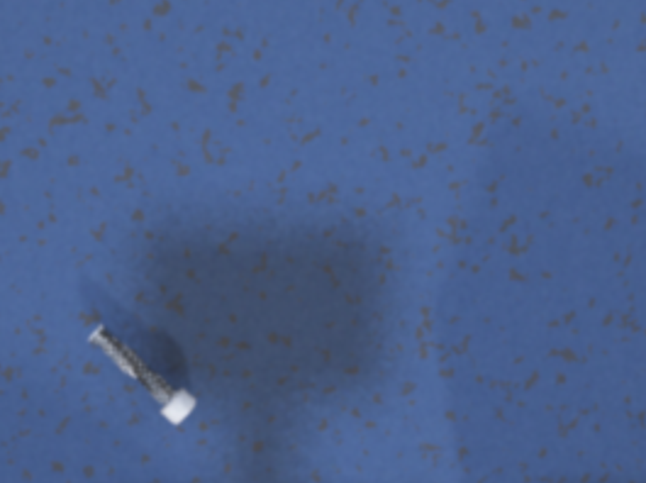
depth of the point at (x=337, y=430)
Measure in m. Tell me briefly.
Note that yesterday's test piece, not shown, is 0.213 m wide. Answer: The point at (x=337, y=430) is at a depth of 0.229 m.
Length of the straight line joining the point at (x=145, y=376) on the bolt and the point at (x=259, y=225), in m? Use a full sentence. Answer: The 3D distance between the point at (x=145, y=376) on the bolt and the point at (x=259, y=225) comes to 0.037 m.
